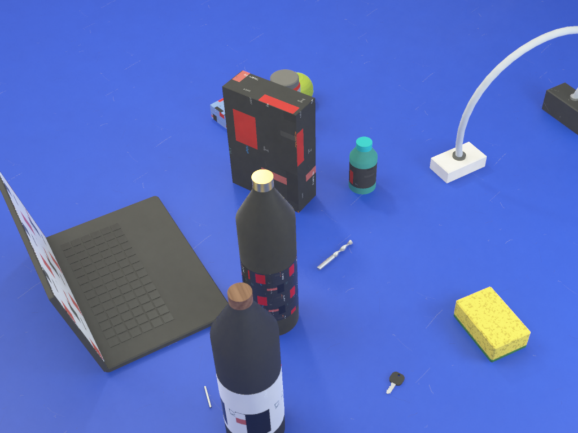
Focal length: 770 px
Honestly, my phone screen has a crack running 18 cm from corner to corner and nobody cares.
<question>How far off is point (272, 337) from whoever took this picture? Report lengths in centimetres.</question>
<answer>Depth: 96.2 cm.</answer>
